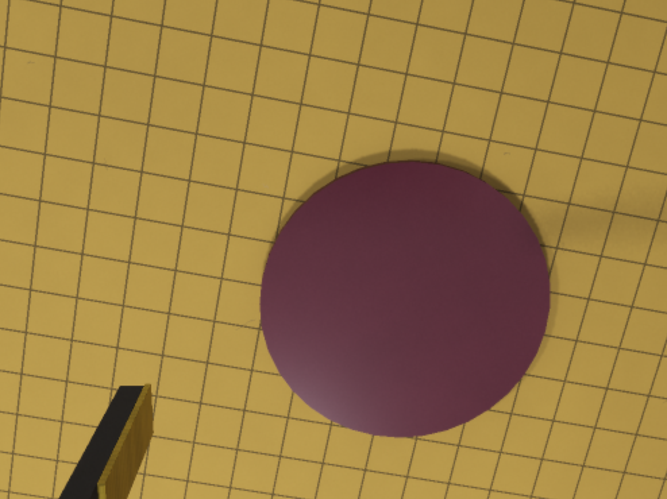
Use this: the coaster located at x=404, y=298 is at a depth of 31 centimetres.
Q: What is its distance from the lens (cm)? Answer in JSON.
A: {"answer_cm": 31}
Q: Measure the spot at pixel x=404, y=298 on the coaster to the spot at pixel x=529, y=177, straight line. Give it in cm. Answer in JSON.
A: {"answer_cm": 6.6}
